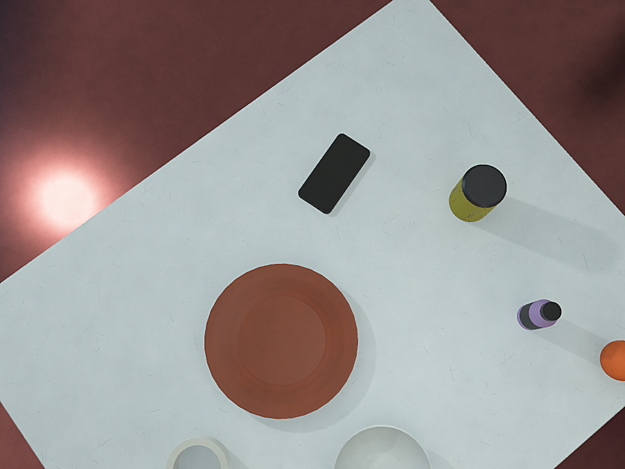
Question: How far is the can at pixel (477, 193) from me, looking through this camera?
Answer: Approx. 107.9 cm

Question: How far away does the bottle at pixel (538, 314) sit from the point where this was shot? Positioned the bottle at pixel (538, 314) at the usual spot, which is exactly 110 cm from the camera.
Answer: 110 cm

